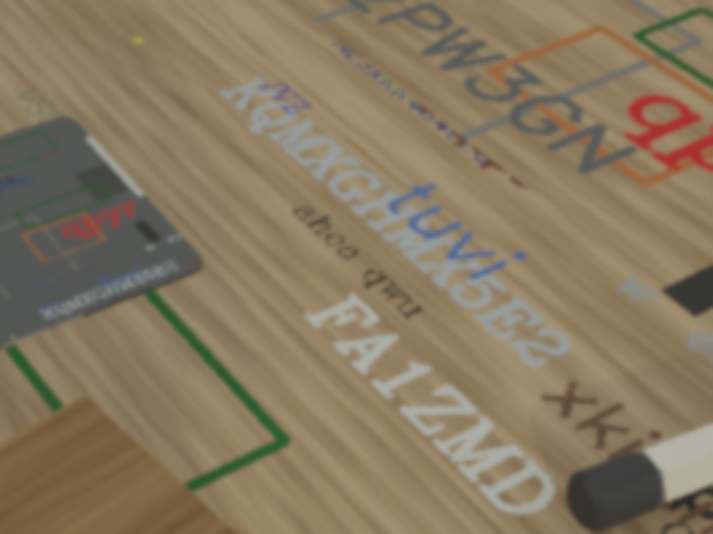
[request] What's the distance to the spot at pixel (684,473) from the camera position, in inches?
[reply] 8.5 in
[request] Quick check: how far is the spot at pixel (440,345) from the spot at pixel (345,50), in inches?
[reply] 3.6 in
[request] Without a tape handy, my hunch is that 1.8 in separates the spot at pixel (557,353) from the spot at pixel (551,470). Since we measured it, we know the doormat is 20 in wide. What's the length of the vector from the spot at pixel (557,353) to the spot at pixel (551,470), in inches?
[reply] 1 in
